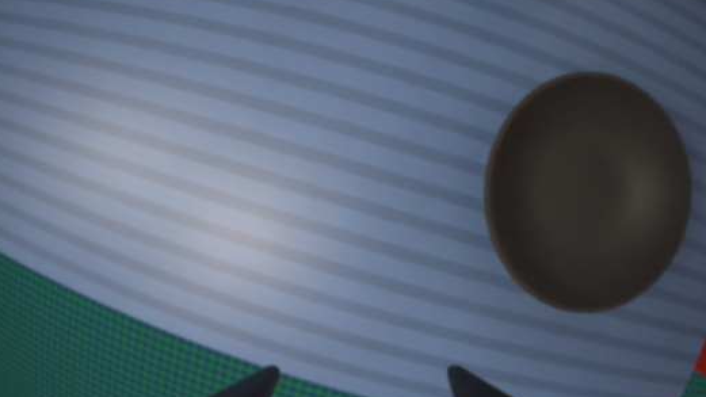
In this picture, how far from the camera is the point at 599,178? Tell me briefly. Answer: About 26.6cm from the camera.
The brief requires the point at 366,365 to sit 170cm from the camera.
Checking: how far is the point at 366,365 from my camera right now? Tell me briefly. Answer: The depth is 28.4cm.
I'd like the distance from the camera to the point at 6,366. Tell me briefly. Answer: Maybe 129.6cm.
